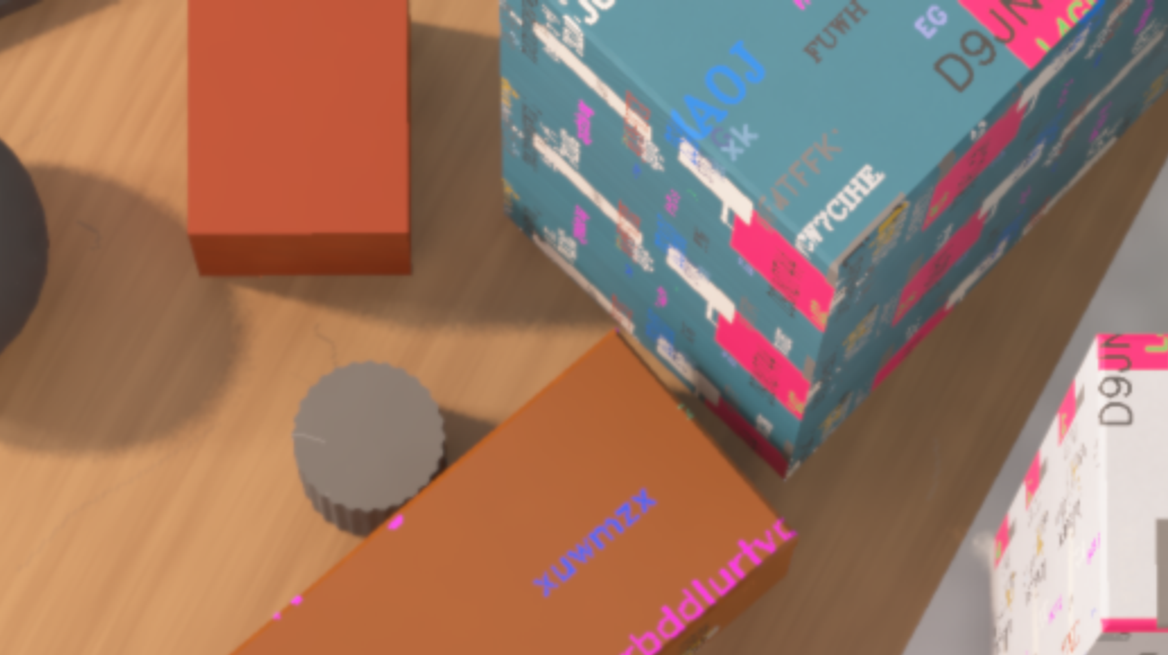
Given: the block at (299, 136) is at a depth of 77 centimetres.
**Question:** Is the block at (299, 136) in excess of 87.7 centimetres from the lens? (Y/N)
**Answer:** N

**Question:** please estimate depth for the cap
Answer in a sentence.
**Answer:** The depth is 76.9 centimetres.

